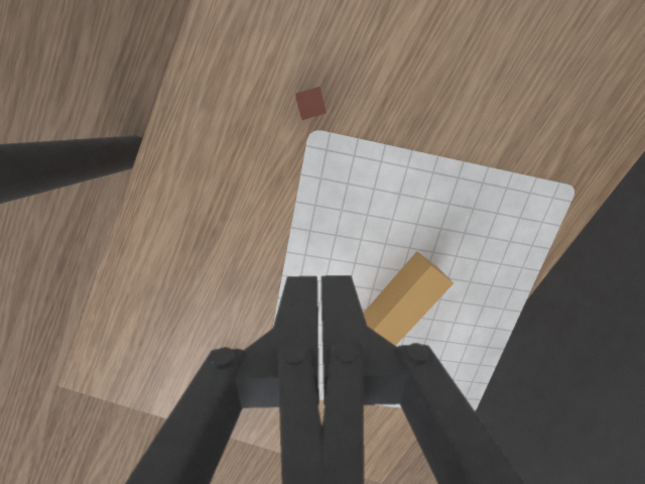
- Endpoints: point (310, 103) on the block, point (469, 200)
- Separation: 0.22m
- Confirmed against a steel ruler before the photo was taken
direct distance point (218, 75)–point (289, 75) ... 0.072m
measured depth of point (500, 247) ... 0.42m
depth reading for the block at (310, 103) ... 0.323m
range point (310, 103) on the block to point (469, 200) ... 0.22m
